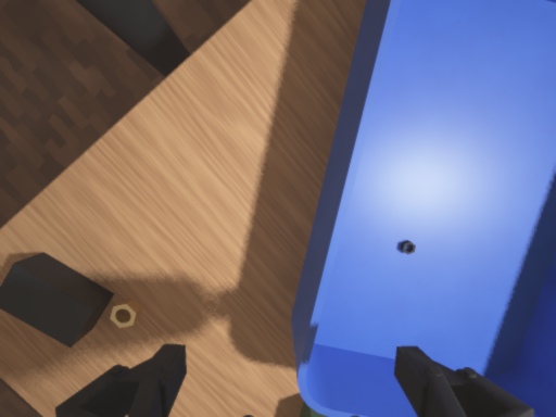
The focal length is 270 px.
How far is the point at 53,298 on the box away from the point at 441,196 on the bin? 308 millimeters
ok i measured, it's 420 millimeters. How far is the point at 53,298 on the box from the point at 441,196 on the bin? 420 millimeters
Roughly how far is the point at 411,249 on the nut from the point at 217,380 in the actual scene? 278 millimeters
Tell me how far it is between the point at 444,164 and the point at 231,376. 348 millimeters
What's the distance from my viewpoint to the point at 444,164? 287 millimeters
